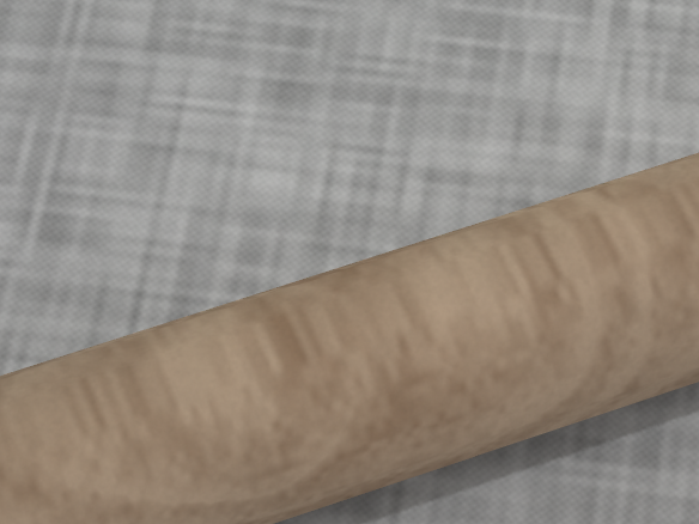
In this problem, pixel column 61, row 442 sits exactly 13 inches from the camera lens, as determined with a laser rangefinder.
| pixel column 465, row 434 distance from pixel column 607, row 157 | 2 inches. |
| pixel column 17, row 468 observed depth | 13 inches. |
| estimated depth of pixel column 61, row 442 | 13 inches. |
